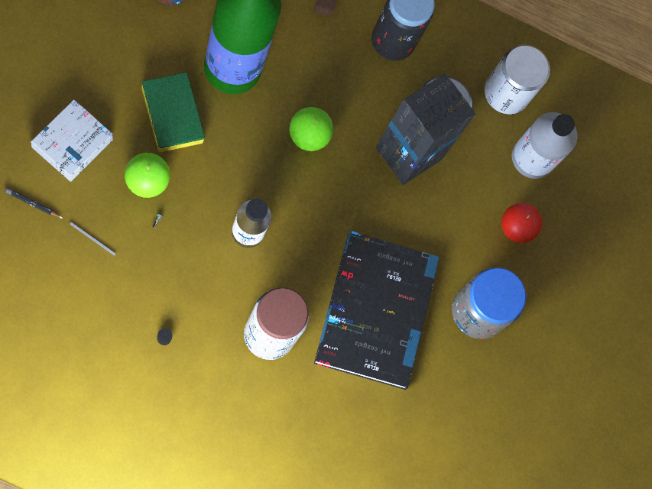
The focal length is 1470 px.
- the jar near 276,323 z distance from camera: 6.5 ft
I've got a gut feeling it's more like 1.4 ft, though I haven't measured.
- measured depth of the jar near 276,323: 6.5 ft
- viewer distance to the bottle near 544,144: 7 ft
